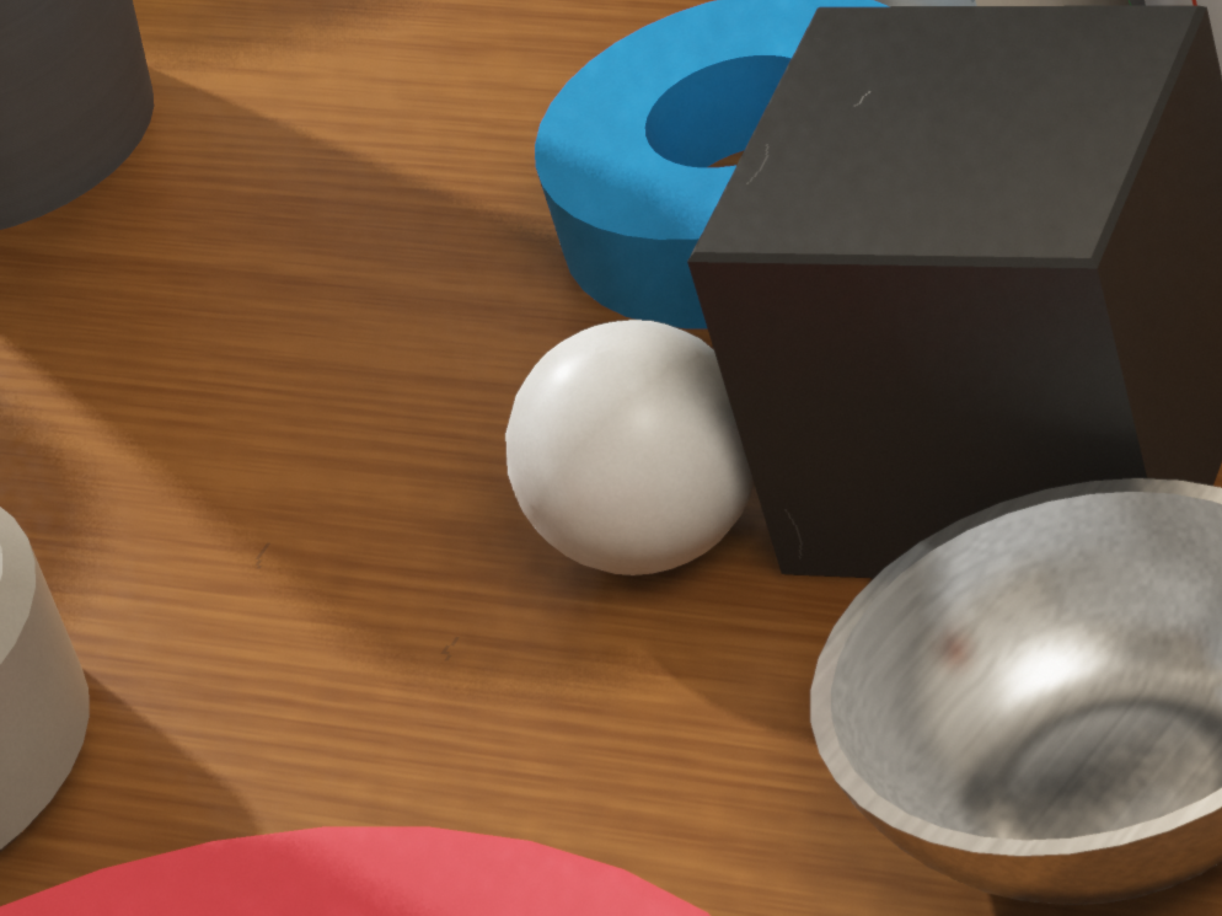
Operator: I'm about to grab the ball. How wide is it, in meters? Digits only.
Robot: 0.036
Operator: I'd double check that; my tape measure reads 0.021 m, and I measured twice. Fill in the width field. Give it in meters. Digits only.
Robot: 0.021
